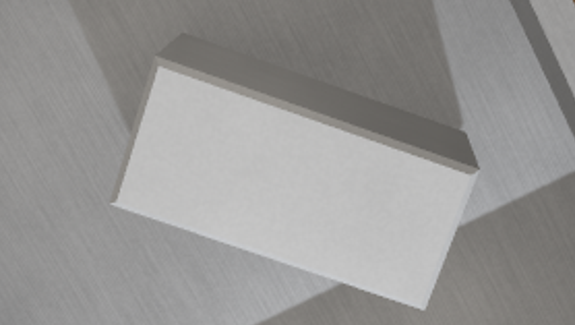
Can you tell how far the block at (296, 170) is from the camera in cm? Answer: Approximately 19.5 cm.
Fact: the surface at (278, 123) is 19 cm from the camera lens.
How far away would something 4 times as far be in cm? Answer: 76 cm.
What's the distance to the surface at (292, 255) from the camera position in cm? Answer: Approximately 19.5 cm.
